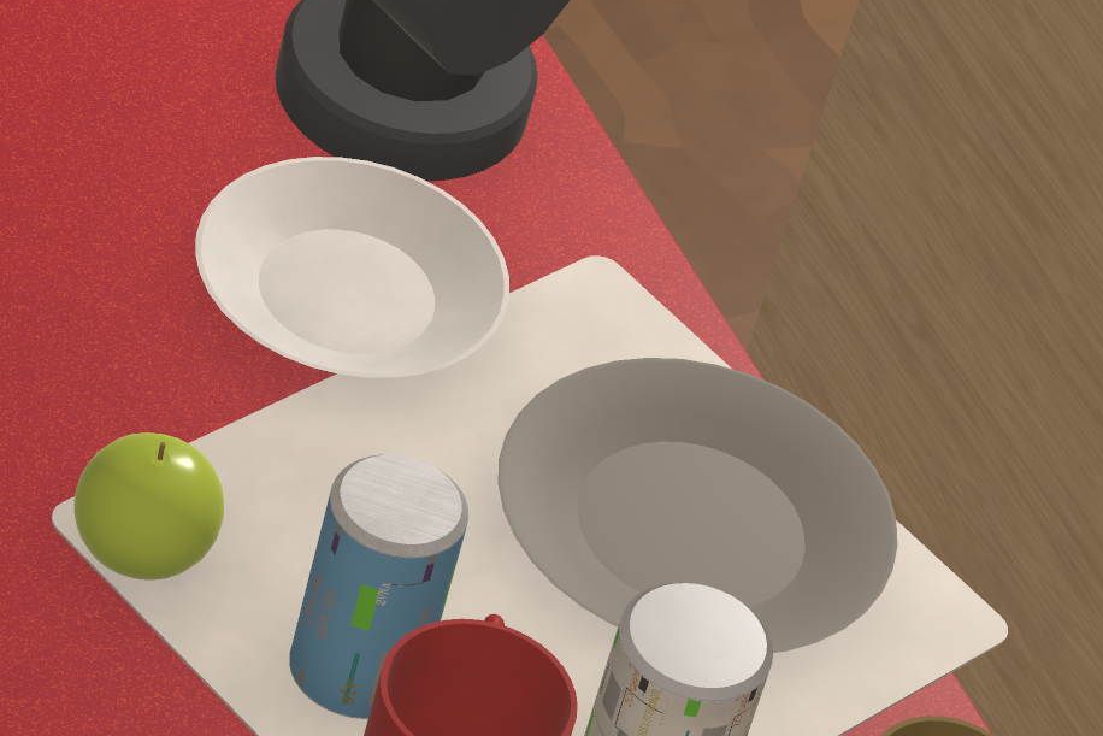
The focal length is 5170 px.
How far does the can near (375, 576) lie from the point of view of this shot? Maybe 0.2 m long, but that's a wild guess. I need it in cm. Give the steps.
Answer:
Actual size ≈ 13.3 cm
Endpoints: (345, 716), (411, 458)
Apparent size = sqrt((411 - 345)^2 + (716 - 458)^2) = 266 px
Distance from the camera = focal length * actual size / apparent size = 5170 * 13.3 / 266 = 258.5 cm
